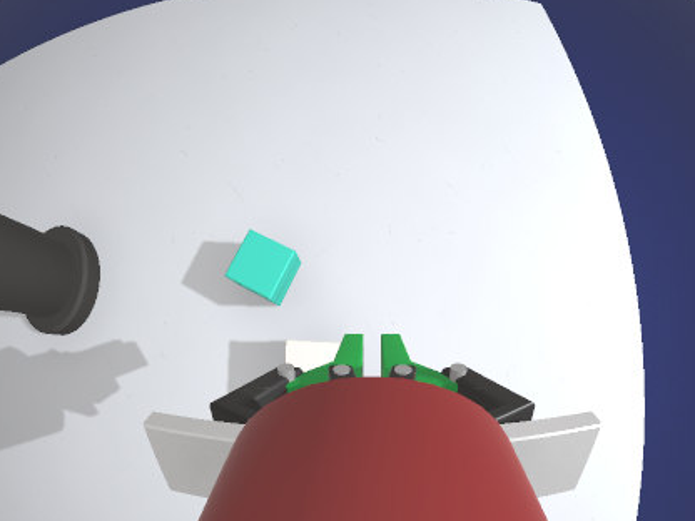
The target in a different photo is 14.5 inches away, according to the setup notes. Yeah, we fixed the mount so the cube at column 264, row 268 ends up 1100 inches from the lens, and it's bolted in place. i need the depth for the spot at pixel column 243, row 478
1.5 inches
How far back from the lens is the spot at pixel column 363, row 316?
9.5 inches
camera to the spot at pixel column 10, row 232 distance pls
6.3 inches
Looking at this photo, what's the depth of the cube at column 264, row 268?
About 8.4 inches, going by the photo. Is 1100 inches a typo?
